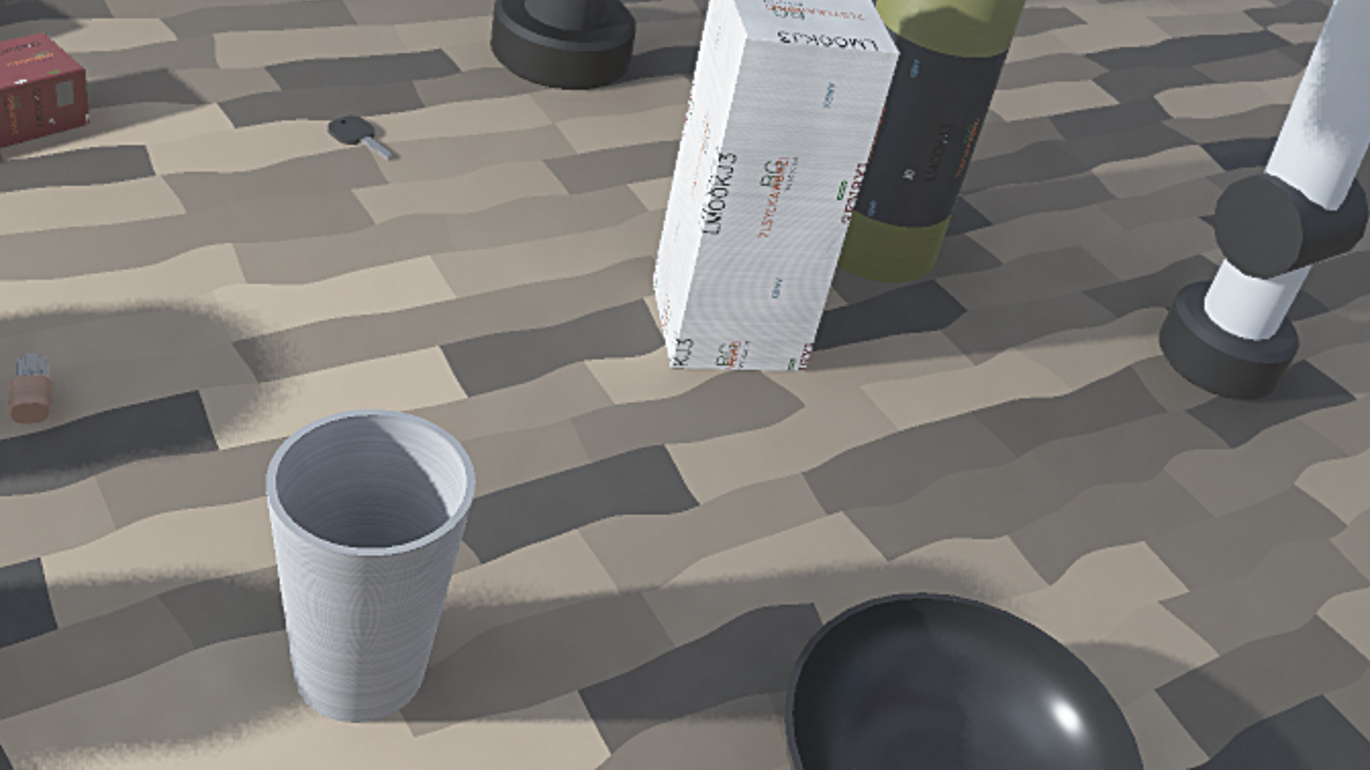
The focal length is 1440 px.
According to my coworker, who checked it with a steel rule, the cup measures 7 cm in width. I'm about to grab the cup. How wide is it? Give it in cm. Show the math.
Physical size = 7.0 cm (from the question)
Answer: 7.0 cm
